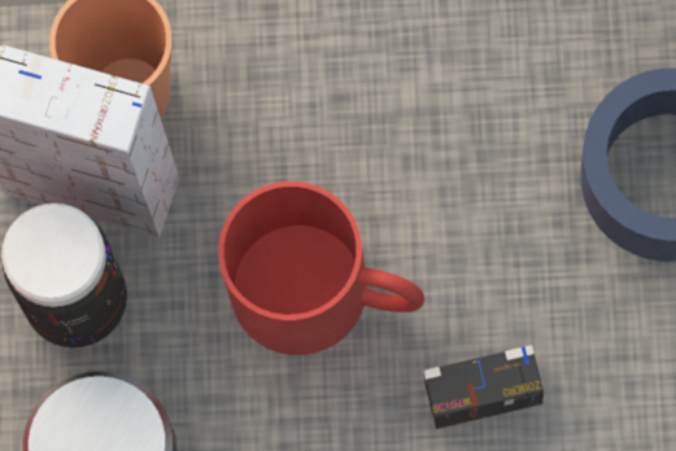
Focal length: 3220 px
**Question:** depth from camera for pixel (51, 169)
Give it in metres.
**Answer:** ~1.8 meters

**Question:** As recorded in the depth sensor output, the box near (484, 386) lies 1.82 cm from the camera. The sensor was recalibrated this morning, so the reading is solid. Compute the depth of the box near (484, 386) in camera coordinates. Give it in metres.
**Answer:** About 1.82 meters, going by the photo. Is 1.82 cm a typo?

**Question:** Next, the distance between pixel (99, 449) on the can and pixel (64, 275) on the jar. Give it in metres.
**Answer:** ~0.11 meters

